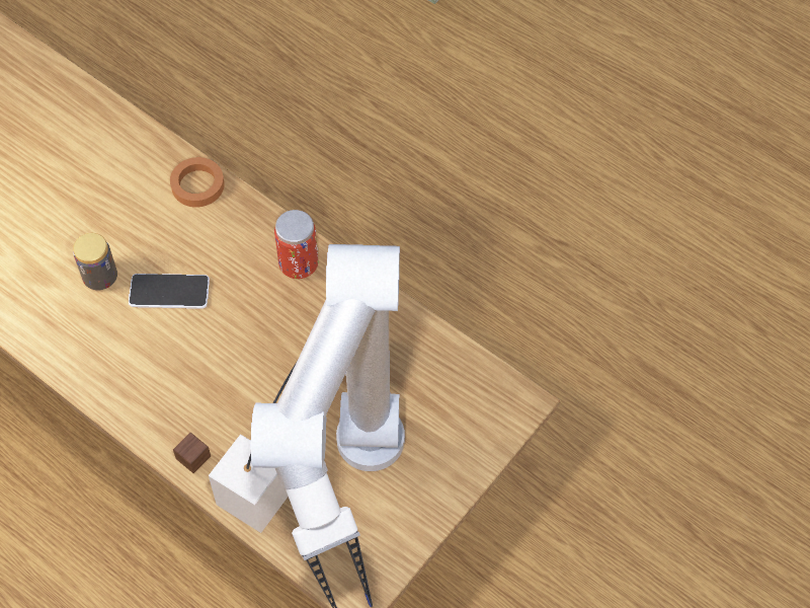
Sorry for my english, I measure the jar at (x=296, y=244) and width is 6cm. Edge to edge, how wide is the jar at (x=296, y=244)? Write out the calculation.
Actual span: about 6.0 cm (given)
Answer: 6.0 cm
